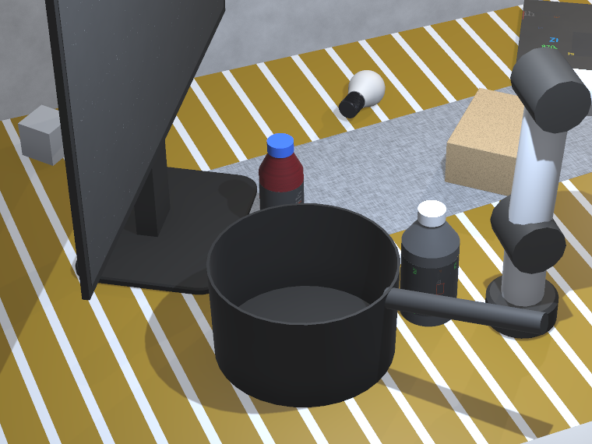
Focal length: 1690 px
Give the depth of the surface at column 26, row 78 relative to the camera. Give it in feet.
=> 8.1
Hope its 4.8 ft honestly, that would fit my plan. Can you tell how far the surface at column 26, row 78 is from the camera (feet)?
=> 8.1
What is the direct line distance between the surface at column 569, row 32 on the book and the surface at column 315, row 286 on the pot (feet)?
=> 2.1
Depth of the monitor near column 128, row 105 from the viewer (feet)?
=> 5.7
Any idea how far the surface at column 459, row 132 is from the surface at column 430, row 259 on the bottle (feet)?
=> 1
